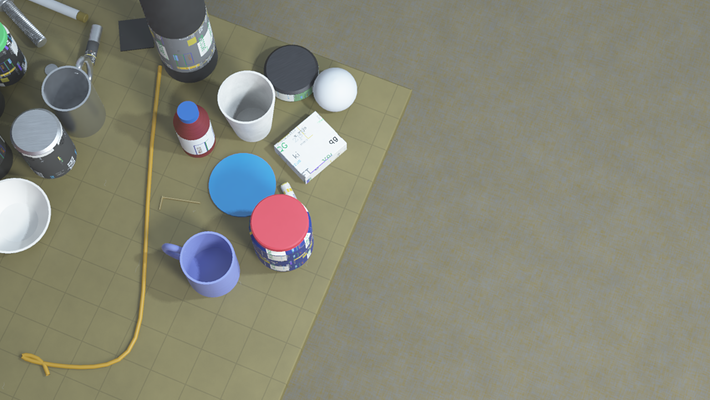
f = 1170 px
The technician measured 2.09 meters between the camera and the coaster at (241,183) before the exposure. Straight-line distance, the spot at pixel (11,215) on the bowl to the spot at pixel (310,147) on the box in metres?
Approximately 0.55 meters.

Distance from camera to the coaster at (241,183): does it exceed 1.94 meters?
Yes.

